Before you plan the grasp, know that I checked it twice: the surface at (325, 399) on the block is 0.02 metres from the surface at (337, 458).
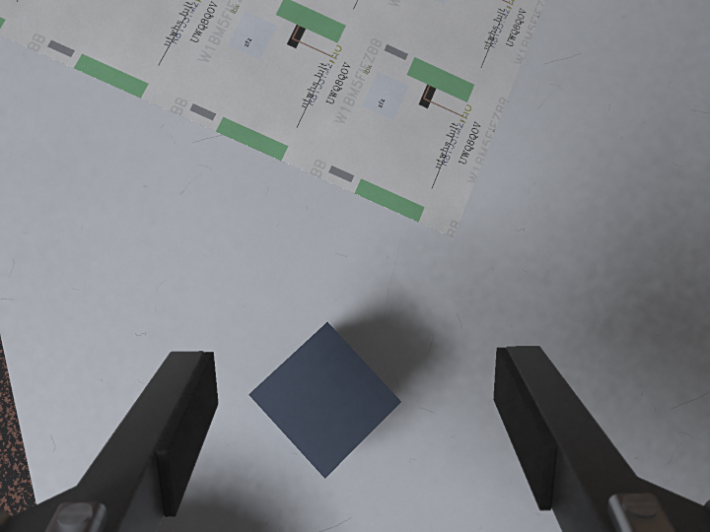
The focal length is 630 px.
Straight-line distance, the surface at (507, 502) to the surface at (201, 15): 0.26 metres.
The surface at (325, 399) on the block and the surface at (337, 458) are 0.02 metres apart.
